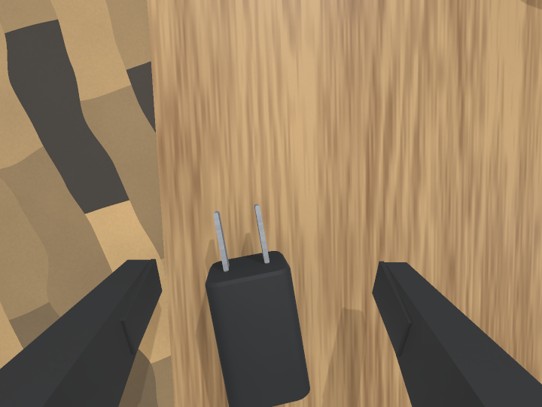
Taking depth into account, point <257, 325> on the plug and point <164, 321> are 41 millimetres apart.
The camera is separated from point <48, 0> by 98 millimetres.
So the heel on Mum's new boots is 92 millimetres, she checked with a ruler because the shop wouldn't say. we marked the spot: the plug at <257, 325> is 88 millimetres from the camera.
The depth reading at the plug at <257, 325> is 88 millimetres.
